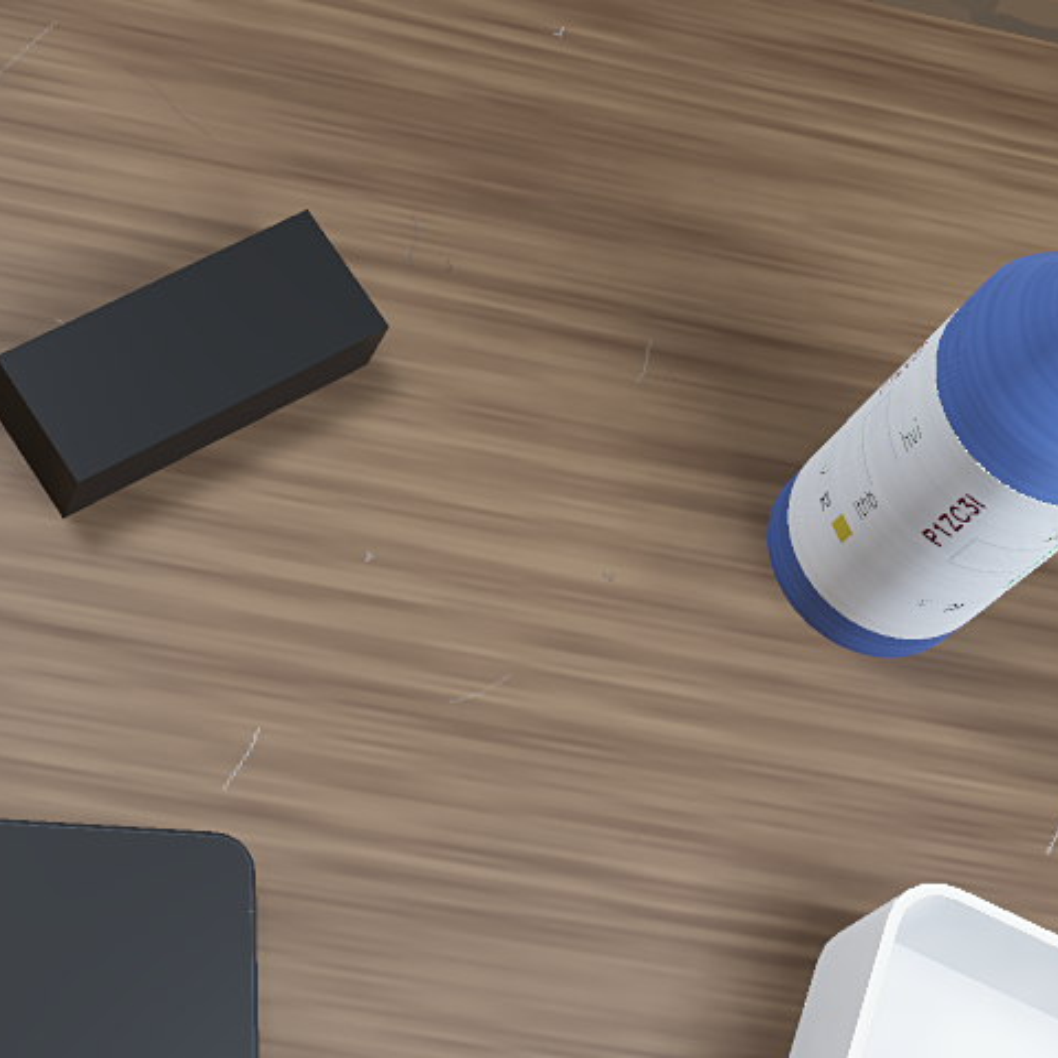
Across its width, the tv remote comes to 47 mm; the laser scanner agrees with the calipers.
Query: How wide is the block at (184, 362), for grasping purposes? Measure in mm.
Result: ~47 mm
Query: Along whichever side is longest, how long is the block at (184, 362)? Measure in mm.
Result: ~108 mm
